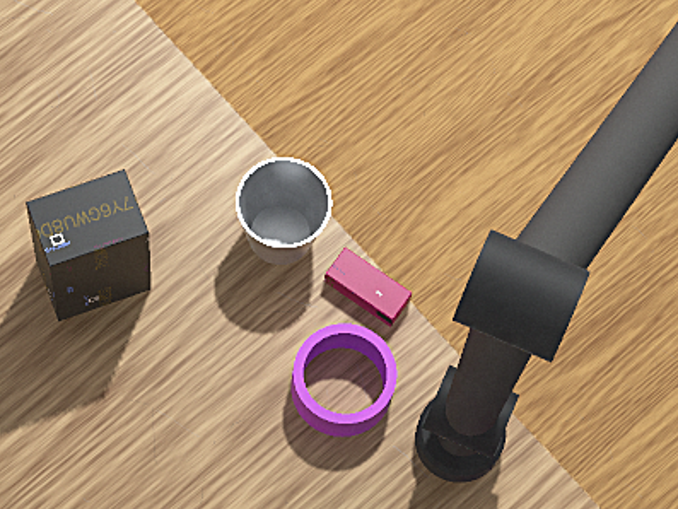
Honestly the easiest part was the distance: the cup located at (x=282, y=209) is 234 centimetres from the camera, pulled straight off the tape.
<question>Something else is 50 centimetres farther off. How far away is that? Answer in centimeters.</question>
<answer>284</answer>
